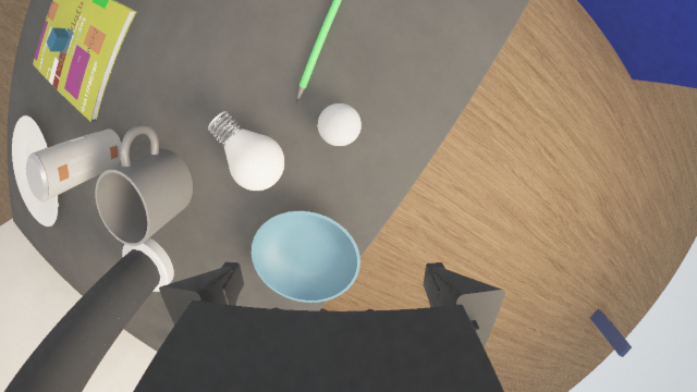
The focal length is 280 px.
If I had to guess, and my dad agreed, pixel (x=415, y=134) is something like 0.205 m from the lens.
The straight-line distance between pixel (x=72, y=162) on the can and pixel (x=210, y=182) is 0.17 m.
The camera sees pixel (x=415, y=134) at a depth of 0.27 m.
